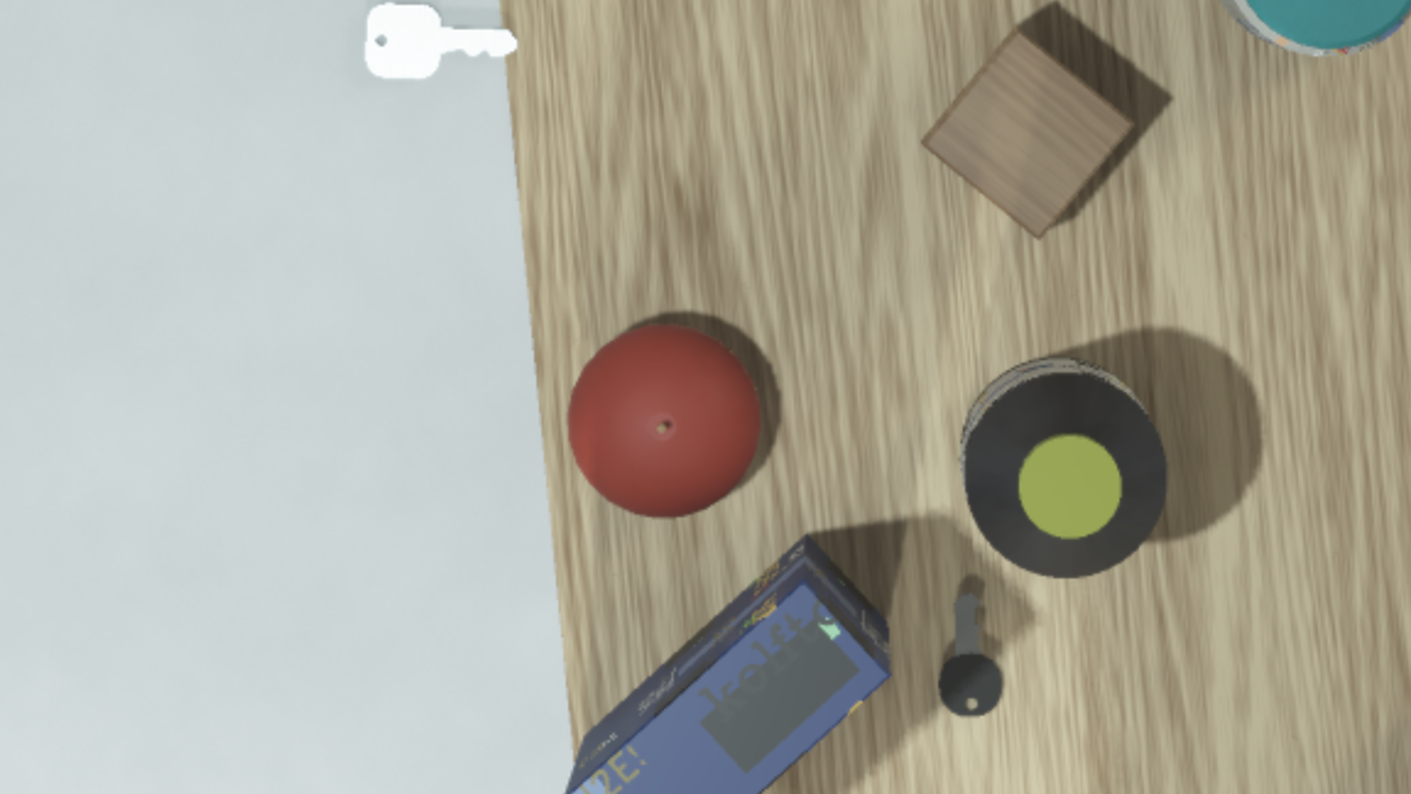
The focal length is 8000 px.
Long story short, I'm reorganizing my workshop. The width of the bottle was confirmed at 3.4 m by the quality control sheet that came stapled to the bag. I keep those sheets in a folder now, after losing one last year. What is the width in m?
About 0.06 m, going by the photo. Is 3.4 m a typo?

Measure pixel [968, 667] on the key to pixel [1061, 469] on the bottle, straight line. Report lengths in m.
0.16 m

